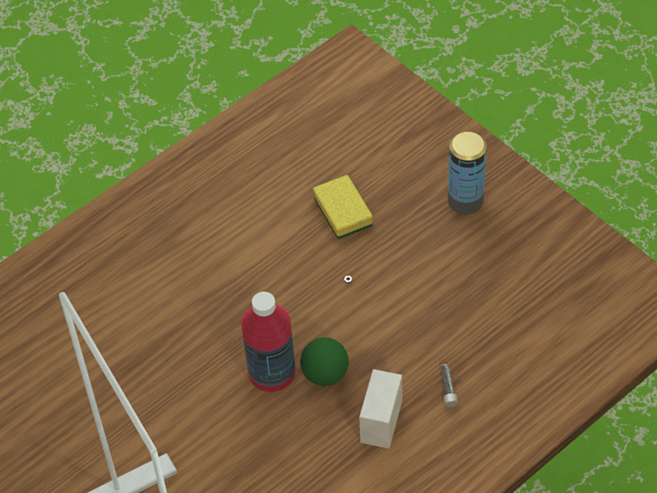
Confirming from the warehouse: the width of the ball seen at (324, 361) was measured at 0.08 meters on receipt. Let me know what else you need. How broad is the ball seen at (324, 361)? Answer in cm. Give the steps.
True span = 8.0 cm (given)
So the width is 8.0 cm.
